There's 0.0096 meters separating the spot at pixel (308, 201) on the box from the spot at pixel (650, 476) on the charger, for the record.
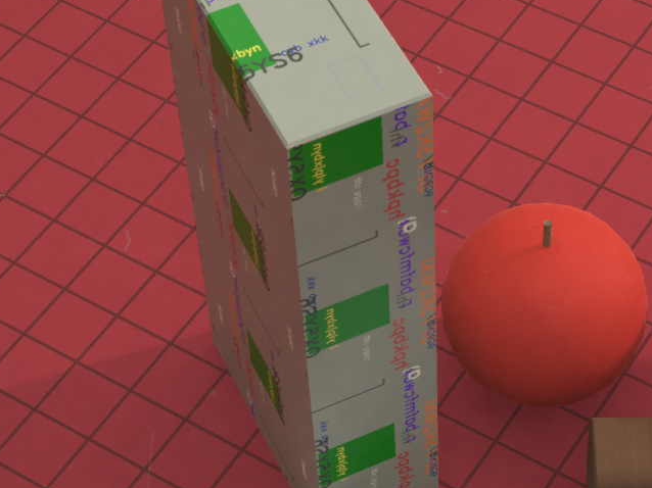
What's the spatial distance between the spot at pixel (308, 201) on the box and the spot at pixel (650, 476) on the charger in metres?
About 0.159 meters, going by the photo. Is 0.0096 meters a typo?
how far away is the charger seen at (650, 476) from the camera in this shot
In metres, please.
0.6 meters.
